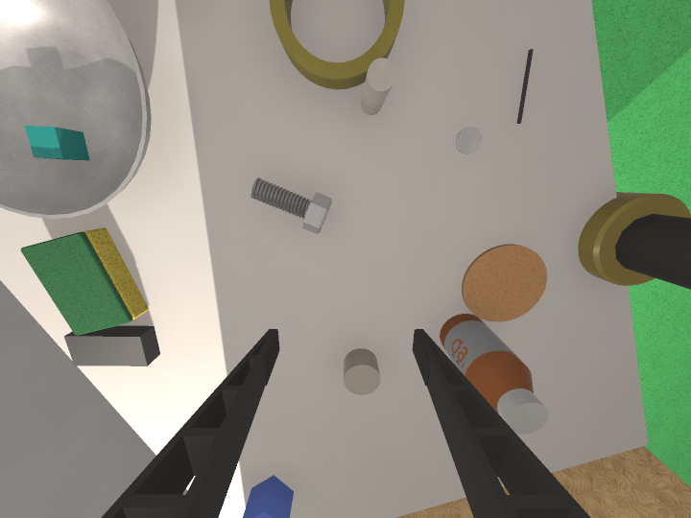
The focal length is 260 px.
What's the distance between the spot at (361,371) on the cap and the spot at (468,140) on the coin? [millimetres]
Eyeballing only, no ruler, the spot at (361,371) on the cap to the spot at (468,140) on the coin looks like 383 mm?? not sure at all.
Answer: about 249 mm
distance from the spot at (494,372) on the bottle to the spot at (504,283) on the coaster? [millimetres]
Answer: about 102 mm
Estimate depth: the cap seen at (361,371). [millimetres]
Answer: about 274 mm
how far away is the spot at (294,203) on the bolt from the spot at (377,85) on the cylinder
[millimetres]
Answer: about 110 mm
